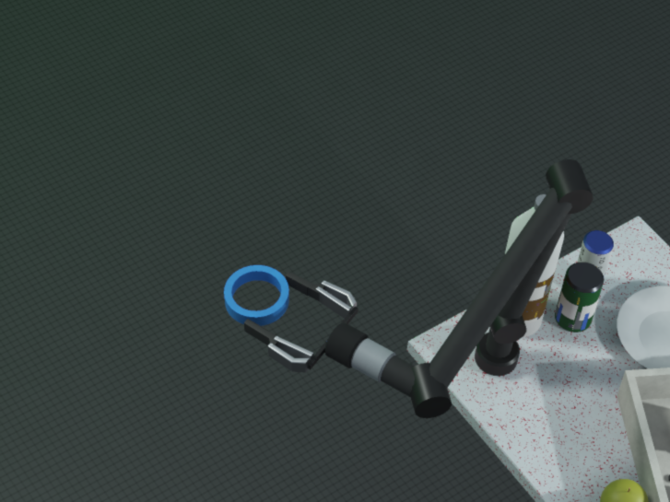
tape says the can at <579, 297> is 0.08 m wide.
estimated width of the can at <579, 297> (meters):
0.08
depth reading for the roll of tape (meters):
3.29
